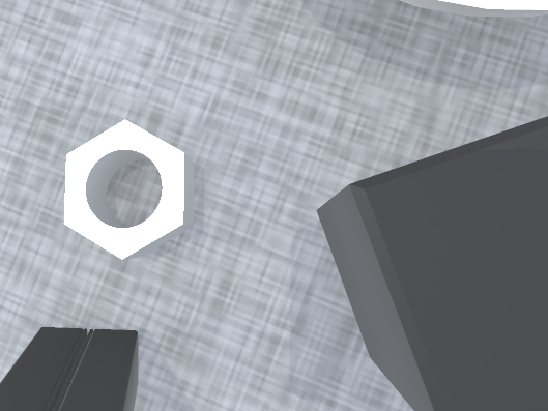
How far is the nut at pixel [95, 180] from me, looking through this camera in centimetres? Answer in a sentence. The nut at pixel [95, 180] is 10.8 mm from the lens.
It looks closer to 10.8 cm, so I'd double-check that 10.8 mm.
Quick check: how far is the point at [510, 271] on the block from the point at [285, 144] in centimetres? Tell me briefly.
approx 6.4 cm
